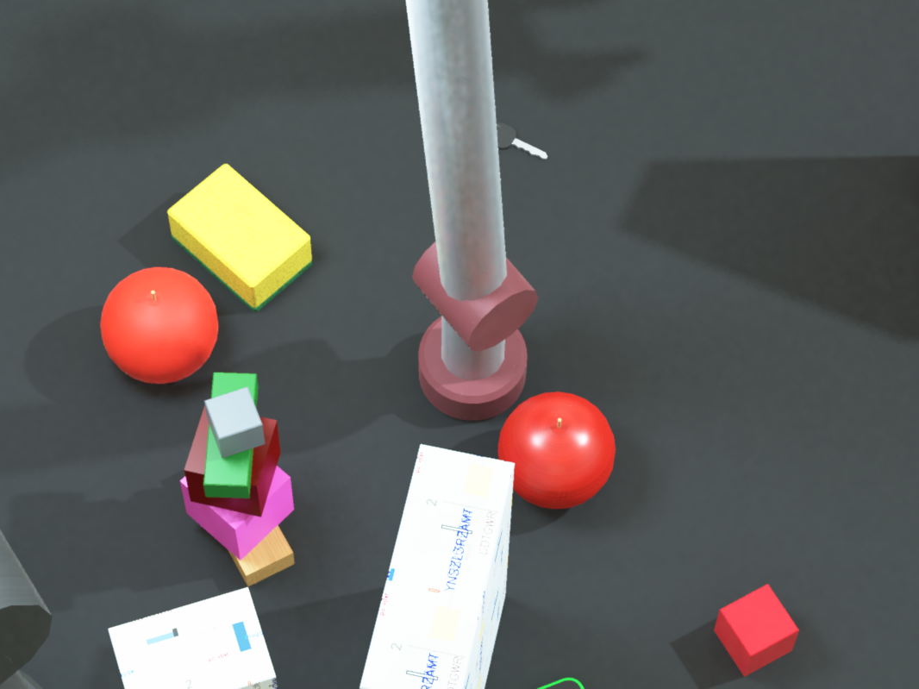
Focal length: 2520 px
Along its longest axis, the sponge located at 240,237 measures 0.3 ft.
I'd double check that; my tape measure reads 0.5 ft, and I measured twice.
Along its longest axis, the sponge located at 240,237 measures 0.5 ft.
